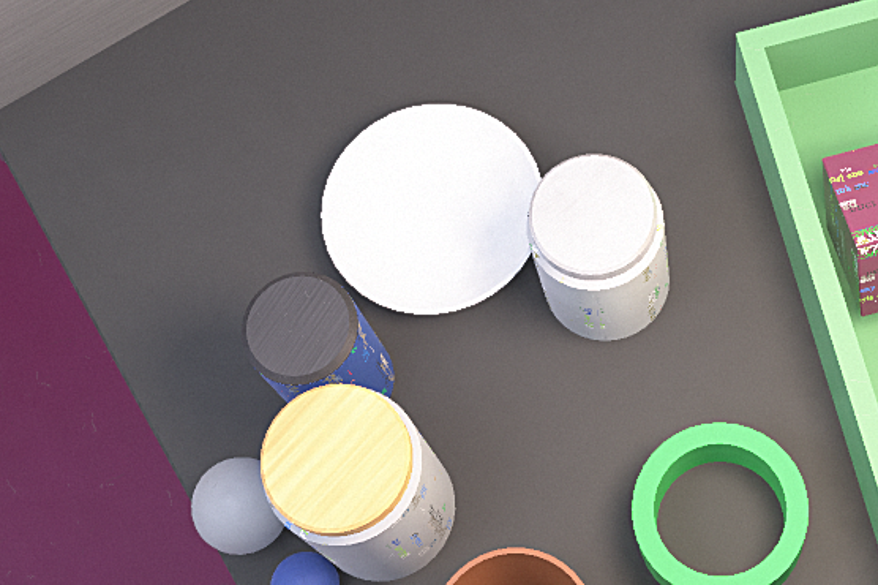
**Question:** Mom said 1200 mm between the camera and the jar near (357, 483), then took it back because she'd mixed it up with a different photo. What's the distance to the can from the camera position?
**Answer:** 982 mm

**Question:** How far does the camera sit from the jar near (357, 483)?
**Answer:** 925 mm

